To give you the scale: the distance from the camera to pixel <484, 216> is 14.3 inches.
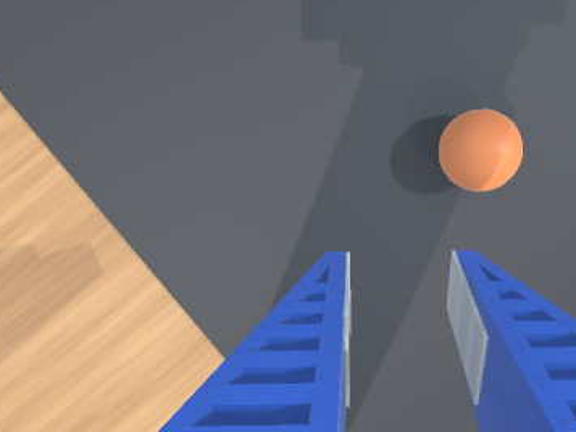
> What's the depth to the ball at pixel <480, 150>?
Depth: 11.6 inches.
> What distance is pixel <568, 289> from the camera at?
15.1 inches.
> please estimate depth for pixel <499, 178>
That's 11.8 inches.
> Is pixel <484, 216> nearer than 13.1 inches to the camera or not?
no
